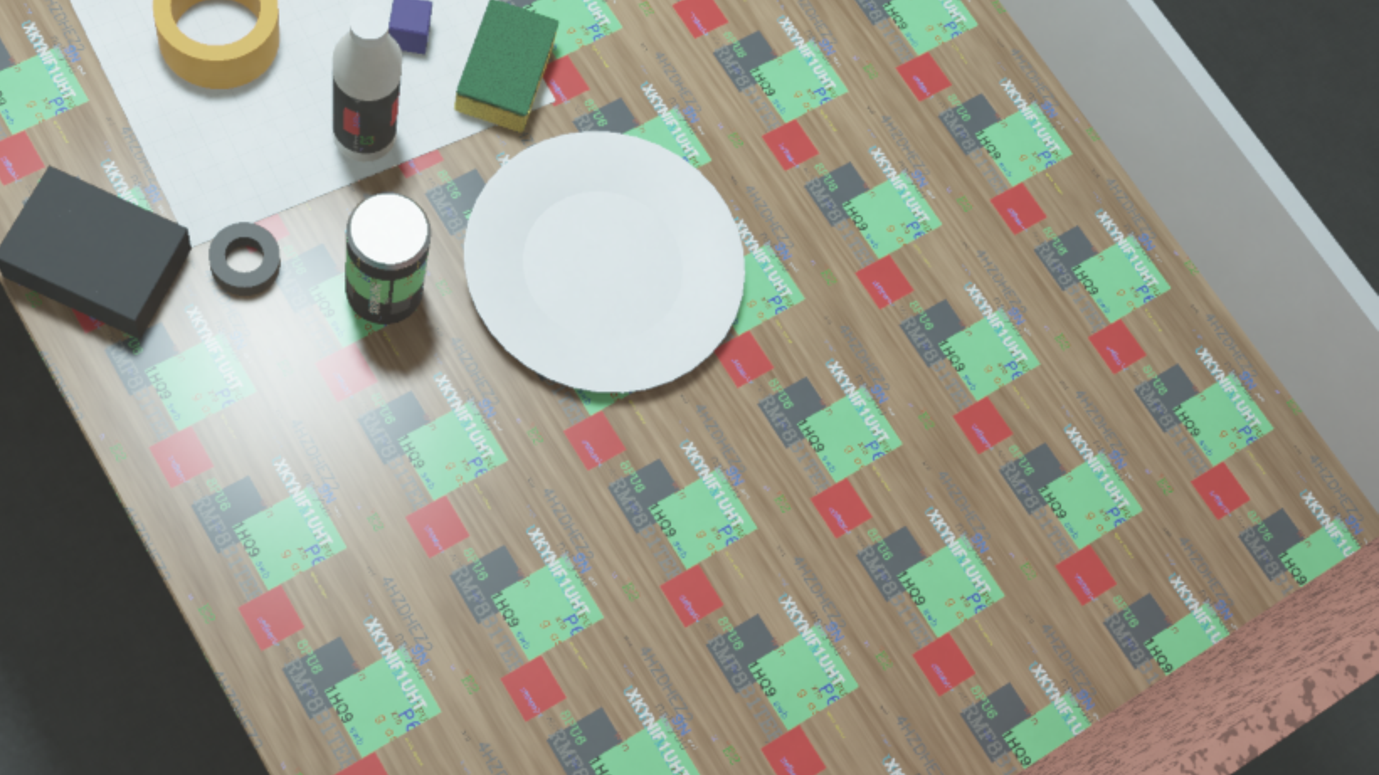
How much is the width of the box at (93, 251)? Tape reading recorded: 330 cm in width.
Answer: I think there's been a mix-up: it looks like 13 cm, not 330 cm.
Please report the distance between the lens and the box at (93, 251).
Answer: 133 cm
